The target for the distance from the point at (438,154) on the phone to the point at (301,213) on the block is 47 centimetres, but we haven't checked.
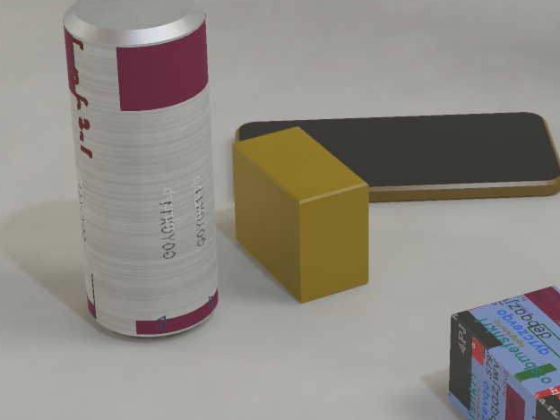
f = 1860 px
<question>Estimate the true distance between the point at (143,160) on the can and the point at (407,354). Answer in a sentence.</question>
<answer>The point at (143,160) on the can and the point at (407,354) are 12.9 centimetres apart.</answer>
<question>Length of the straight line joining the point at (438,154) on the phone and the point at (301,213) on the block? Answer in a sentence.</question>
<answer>The vector from the point at (438,154) on the phone to the point at (301,213) on the block has a length of 13.4 centimetres.</answer>
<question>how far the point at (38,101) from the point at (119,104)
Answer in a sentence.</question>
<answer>Taking depth into account, the point at (38,101) and the point at (119,104) are 25.2 centimetres apart.</answer>
